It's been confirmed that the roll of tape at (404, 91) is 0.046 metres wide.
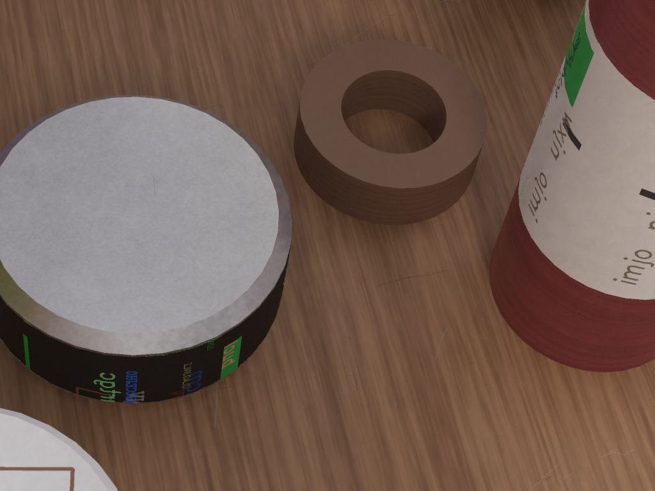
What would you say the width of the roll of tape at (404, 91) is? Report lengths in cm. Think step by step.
Actual size ≈ 4.6 cm (as stated)
There's nothing to calculate: the width is 4.6 cm.
